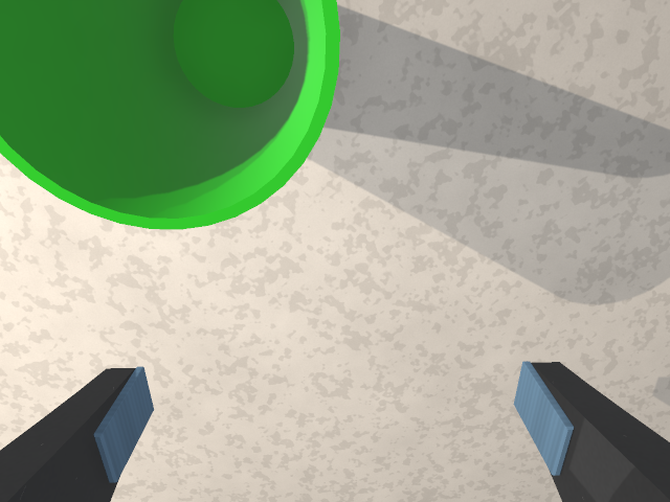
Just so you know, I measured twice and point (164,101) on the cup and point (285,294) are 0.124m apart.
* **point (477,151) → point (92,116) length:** 0.17m
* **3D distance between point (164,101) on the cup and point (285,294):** 0.124m
